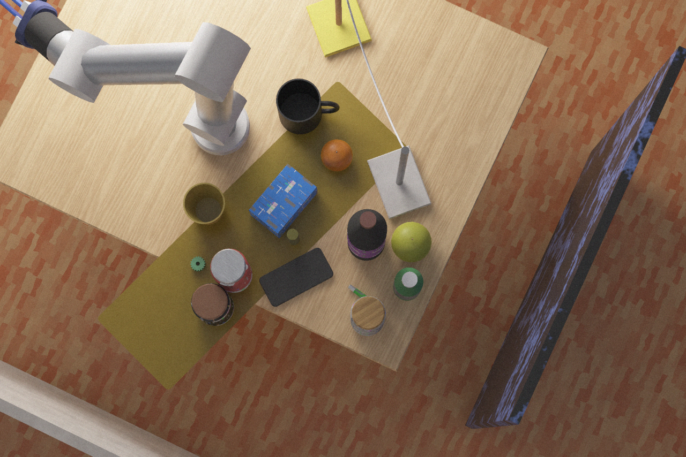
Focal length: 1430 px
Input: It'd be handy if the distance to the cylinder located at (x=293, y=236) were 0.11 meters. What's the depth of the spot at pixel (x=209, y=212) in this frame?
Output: Around 2.91 meters.
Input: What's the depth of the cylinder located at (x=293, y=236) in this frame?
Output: Around 2.83 meters.
